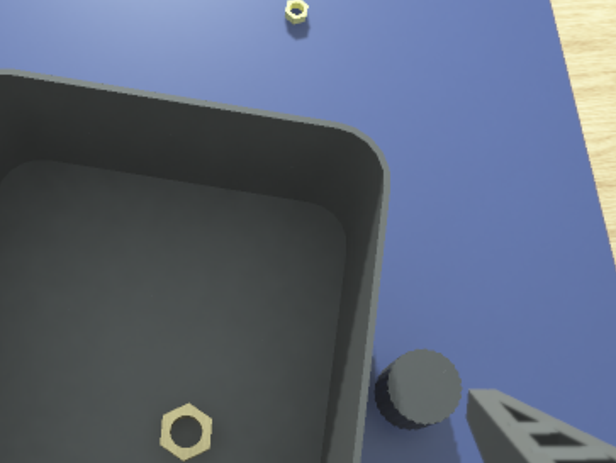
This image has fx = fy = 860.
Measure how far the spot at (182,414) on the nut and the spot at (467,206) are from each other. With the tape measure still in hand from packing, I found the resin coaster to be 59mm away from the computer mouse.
156mm.

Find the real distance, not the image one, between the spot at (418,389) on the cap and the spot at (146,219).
133mm.

